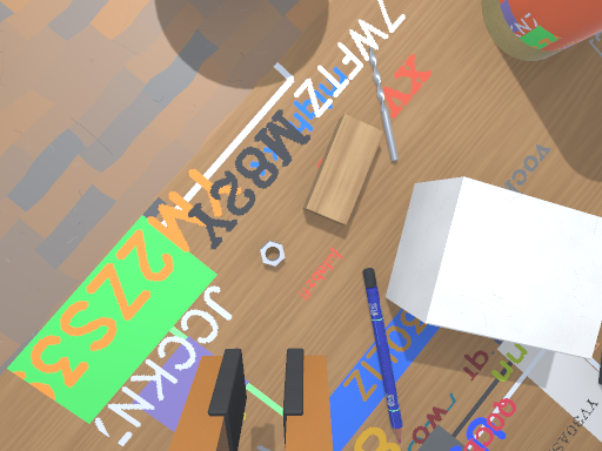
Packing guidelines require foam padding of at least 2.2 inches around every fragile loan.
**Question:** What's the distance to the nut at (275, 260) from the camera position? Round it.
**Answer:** 8 inches

